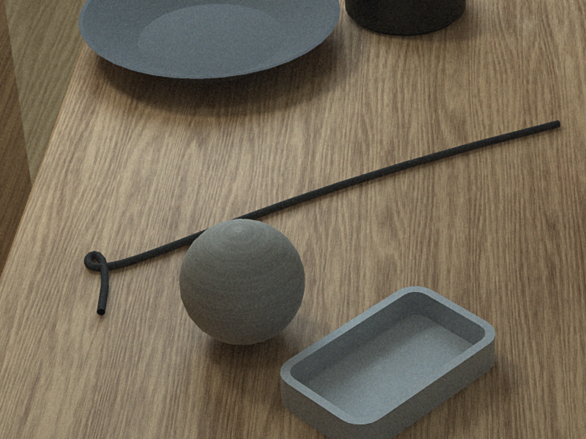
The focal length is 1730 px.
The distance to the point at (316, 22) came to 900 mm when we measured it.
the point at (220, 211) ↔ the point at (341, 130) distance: 87 mm
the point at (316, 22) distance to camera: 900 mm
